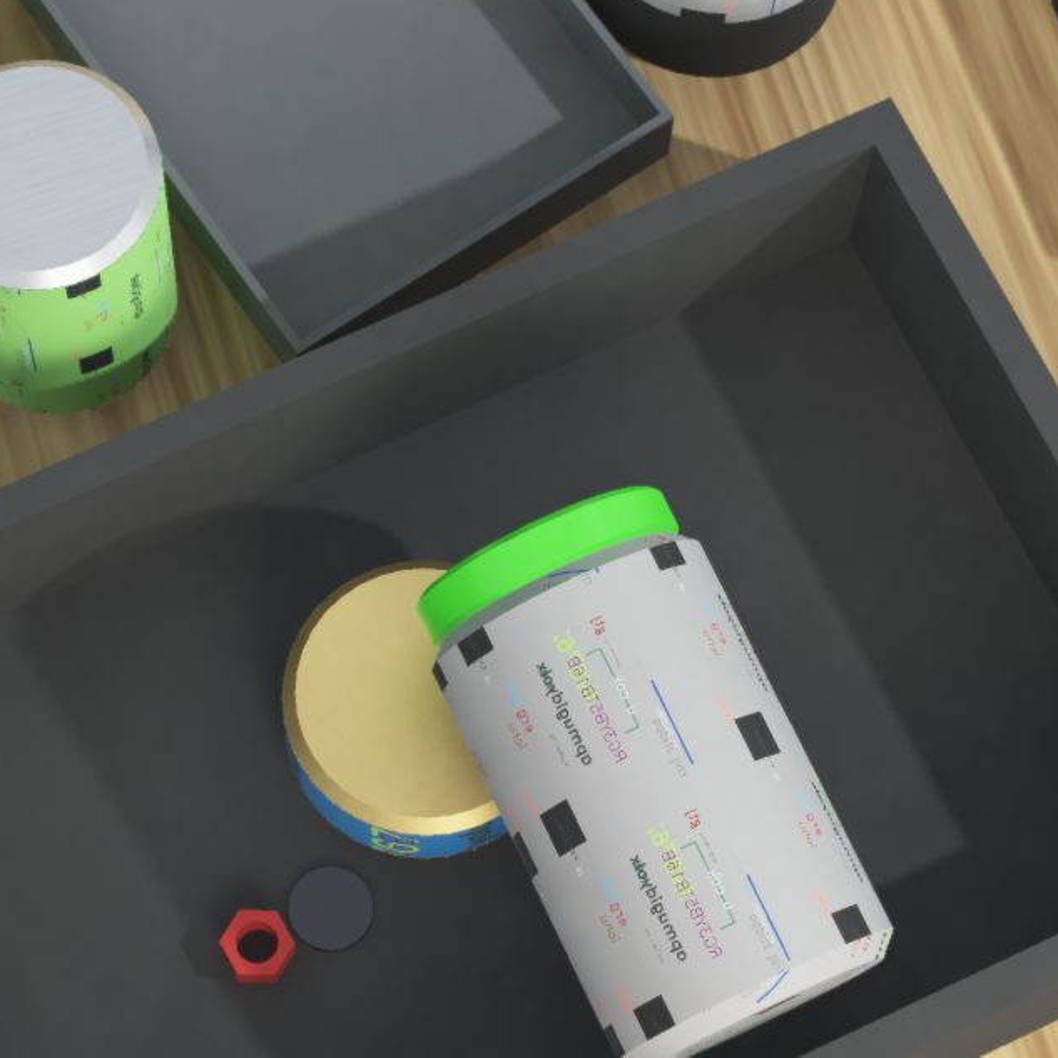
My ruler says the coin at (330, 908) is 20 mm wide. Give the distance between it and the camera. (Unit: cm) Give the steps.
True size: about 2.0 cm, as given
Endpoints: (300, 879), (359, 938)
Size in the image = sqrt((359 - 300)^2 + (938 - 879)^2) = 83 px
Focal length: about 4020 px
Depth = focal length * true size / size in the image = 4020 * 2.0 / 83 = 96.9 cm
